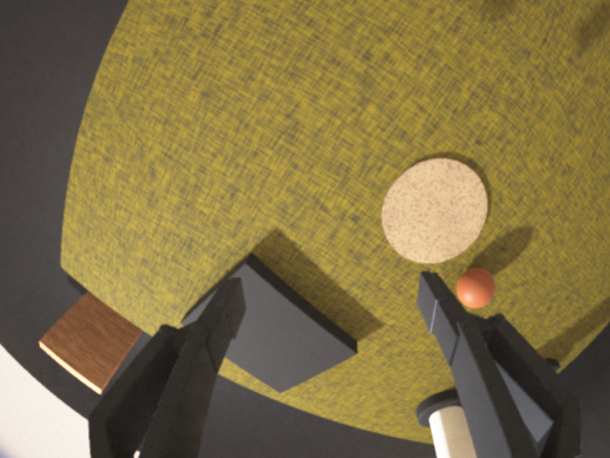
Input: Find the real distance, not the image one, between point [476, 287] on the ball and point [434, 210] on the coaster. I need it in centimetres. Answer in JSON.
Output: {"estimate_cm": 8.2}
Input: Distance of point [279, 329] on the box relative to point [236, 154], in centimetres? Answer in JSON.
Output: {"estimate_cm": 17.8}
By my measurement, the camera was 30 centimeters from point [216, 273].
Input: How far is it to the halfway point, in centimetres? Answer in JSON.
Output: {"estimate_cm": 15}
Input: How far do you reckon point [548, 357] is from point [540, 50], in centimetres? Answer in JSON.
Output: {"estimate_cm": 42.3}
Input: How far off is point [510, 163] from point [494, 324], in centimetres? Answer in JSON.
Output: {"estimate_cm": 19.3}
